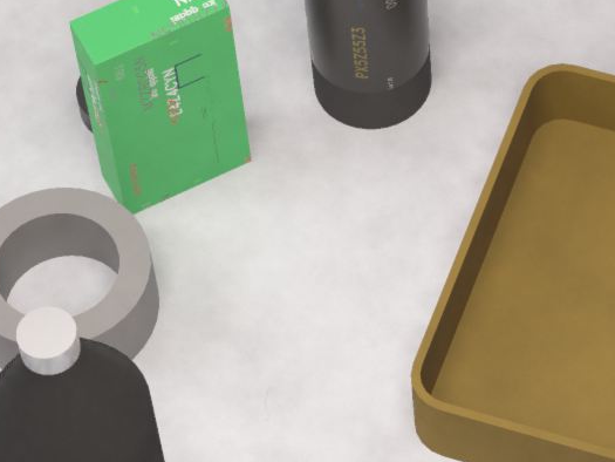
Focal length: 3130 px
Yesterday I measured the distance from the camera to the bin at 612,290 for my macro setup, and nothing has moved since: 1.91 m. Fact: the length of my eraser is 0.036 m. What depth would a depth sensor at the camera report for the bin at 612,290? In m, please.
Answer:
1.91 m.
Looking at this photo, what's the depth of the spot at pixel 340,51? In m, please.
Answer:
1.93 m.
